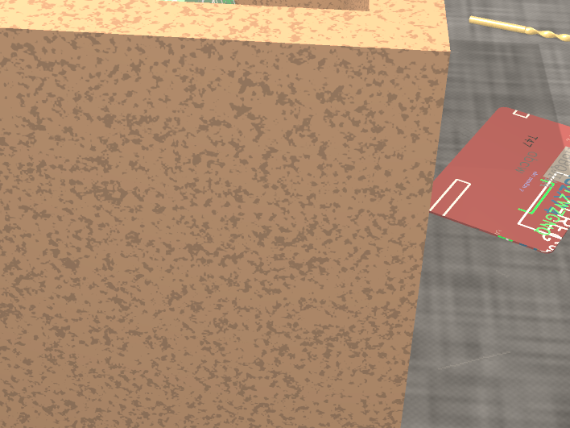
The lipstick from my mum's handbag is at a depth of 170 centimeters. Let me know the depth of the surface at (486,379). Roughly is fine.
37 centimeters
